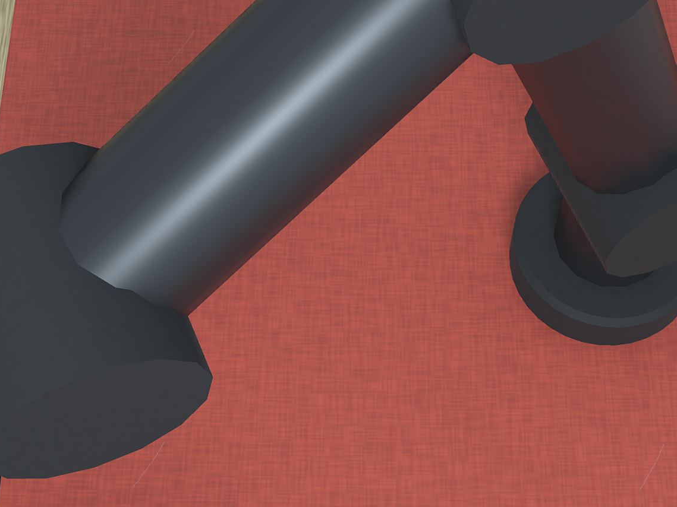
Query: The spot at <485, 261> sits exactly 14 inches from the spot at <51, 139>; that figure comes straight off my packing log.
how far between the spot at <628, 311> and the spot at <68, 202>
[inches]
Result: 19.6 inches.
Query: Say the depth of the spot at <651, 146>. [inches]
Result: 30.9 inches.
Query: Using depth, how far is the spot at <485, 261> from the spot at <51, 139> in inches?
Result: 14 inches.
